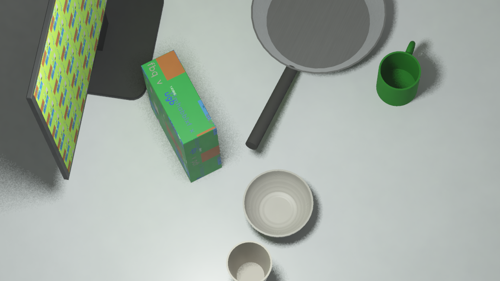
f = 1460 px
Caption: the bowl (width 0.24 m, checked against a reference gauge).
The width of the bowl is 0.24 m.
